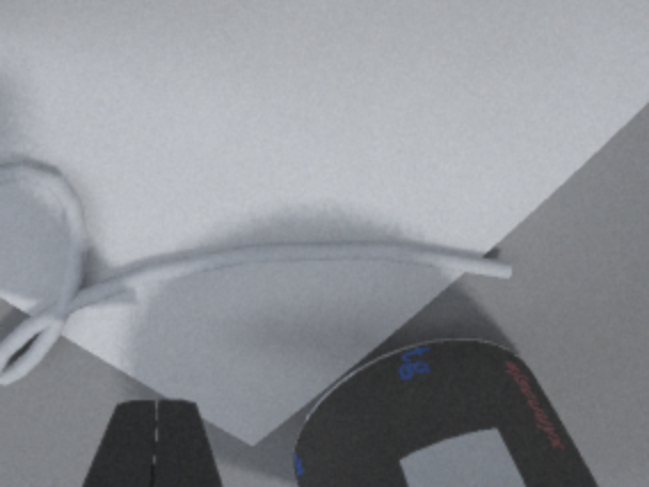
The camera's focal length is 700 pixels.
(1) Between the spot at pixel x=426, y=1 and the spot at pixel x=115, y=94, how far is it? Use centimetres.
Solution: 6 cm
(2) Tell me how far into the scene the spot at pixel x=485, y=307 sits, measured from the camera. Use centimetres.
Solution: 18 cm
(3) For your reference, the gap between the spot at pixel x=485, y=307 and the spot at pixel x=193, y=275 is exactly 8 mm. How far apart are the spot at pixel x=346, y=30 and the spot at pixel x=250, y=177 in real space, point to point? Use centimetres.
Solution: 4 cm
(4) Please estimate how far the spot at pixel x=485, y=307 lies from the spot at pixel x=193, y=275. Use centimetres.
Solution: Roughly 8 cm. The 8 mm figure must have the wrong number or unit.
